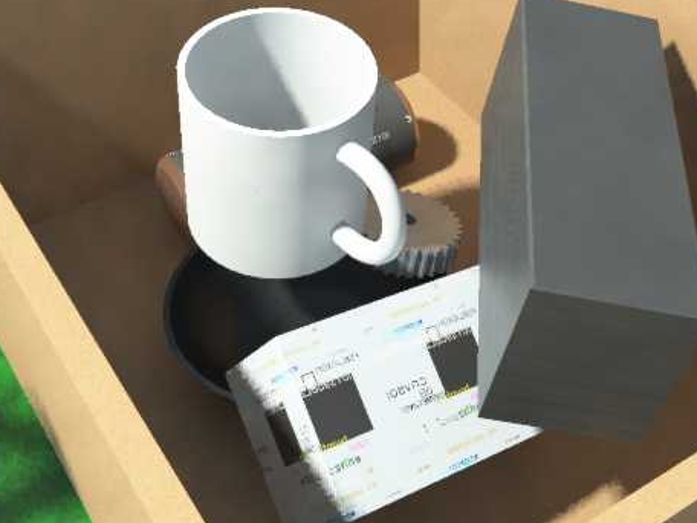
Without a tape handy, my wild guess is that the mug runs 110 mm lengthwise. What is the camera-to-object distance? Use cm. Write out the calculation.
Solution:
Actual span ≈ 11.6 cm
Opposite edges: (265, 9), (305, 275)
Span in pixels = √((305 - 265)² + (275 - 9)²) = 269 px
Focal length ≈ 1160 px
Depth = focal length × actual span / span in pixels = 1160 × 11.6 / 269 = 50.0 cm
